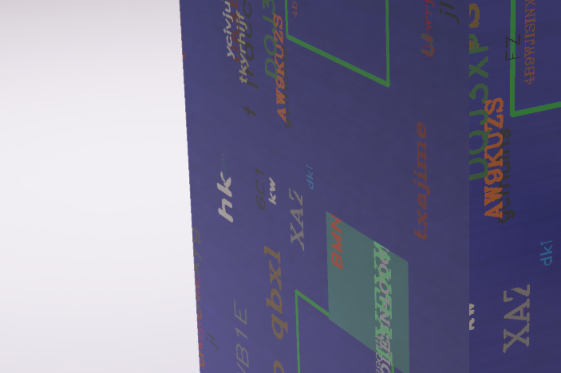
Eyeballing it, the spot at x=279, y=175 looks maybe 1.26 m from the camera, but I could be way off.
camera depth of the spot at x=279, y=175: 0.63 m
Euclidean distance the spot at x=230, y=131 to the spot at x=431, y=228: 0.13 m
